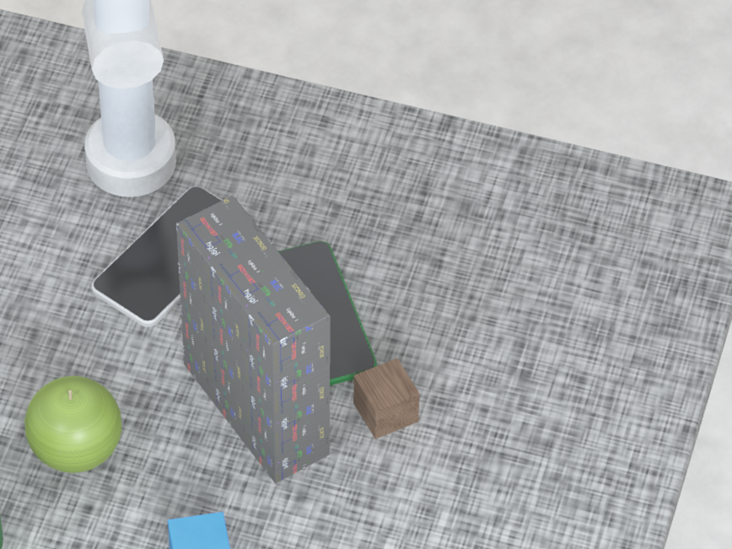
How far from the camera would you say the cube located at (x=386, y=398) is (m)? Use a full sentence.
The camera is separated from the cube located at (x=386, y=398) by 2.93 m.
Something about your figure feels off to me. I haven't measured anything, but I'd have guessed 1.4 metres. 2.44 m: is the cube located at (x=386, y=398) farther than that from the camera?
Yes.
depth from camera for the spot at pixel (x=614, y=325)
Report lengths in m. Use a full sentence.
Seen from the camera, the spot at pixel (x=614, y=325) lies at a depth of 3.03 m.
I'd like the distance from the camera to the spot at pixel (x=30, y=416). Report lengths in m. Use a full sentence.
The z-distance from the camera to the spot at pixel (x=30, y=416) is 2.89 m.
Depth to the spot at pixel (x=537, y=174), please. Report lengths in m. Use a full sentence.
The spot at pixel (x=537, y=174) sits 3.14 m from the camera.
